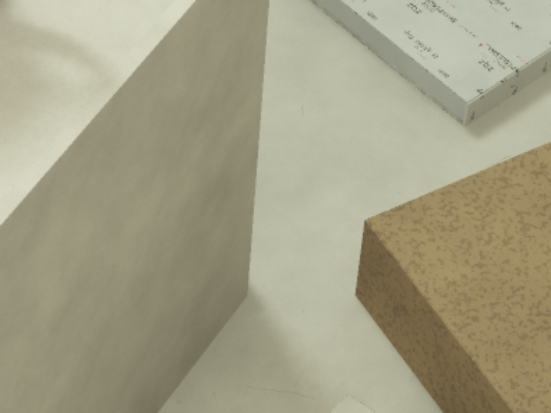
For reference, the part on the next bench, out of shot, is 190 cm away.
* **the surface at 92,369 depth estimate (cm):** 111
